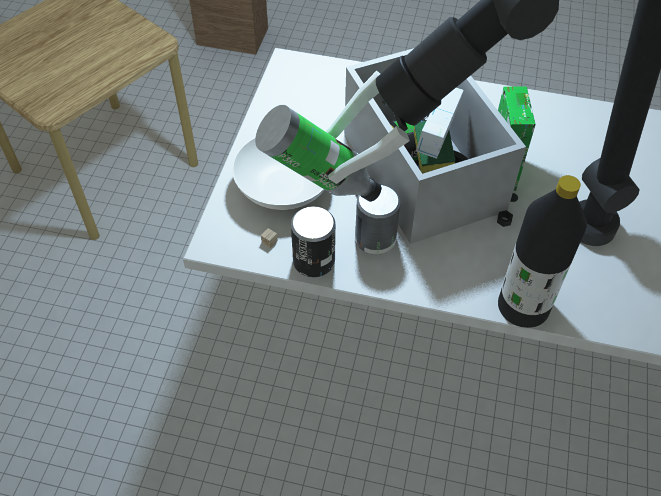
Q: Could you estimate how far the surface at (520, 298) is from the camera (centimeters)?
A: about 125.2 cm
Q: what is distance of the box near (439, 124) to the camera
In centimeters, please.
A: about 132 cm
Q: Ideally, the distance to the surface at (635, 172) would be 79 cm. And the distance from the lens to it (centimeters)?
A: about 151.6 cm
